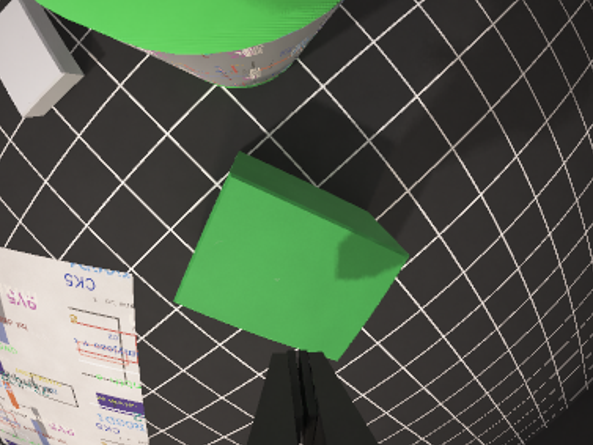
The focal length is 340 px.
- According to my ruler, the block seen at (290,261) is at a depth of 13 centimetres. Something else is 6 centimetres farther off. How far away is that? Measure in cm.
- 19 centimetres
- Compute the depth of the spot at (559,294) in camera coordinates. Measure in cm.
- 24 centimetres
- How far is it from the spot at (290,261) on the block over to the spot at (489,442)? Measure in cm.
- 39 centimetres
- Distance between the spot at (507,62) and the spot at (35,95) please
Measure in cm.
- 27 centimetres
